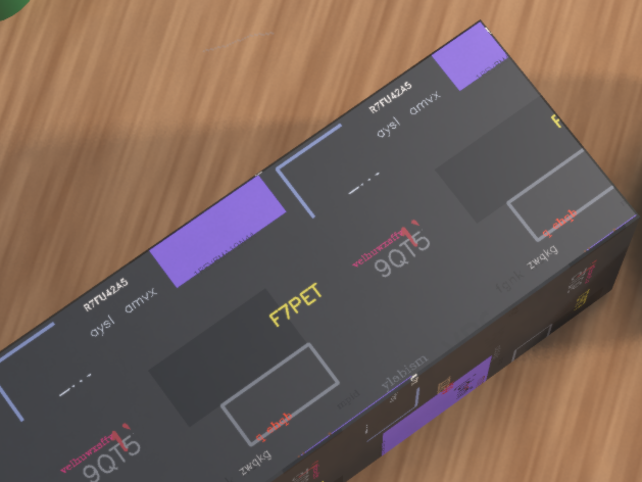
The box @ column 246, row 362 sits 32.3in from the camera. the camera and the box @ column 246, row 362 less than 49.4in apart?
Yep.
